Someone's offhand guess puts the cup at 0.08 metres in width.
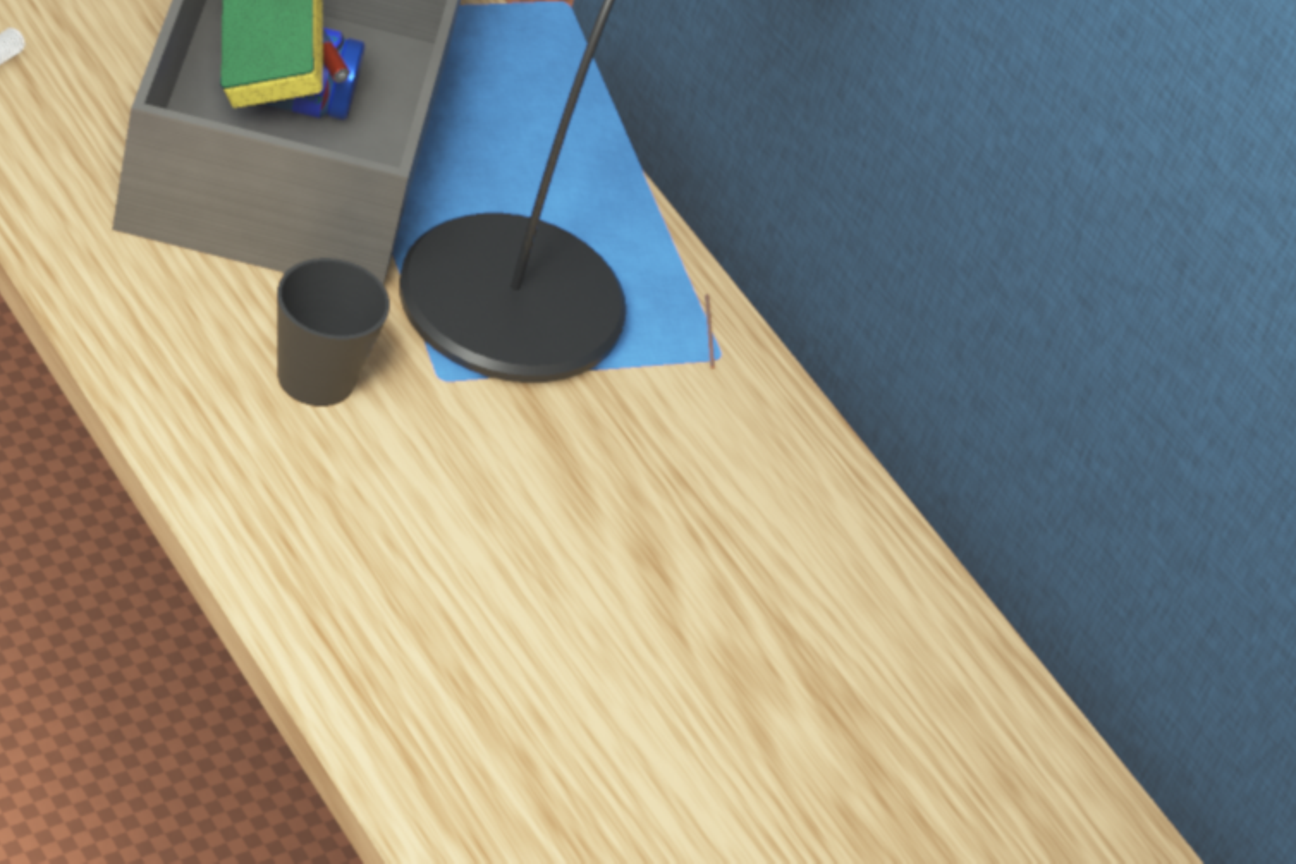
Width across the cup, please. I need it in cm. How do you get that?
Depth ≈ 241.3 cm
Endpoints: (277, 332), (379, 332)
Size in the image = 379 - 277 = 102 px
Focal length ≈ 3510 px
Real size = depth * size in the image / focal length = 241.3 * 102 / 3510 = 7.0 cm
